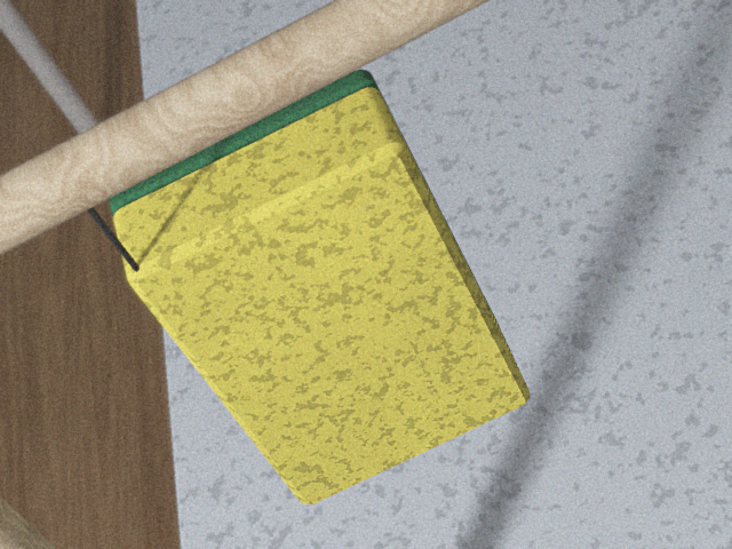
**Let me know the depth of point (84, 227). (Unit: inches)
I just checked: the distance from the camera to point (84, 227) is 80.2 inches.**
The depth is 80.2 inches.

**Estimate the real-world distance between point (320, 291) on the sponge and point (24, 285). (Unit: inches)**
66.3 inches

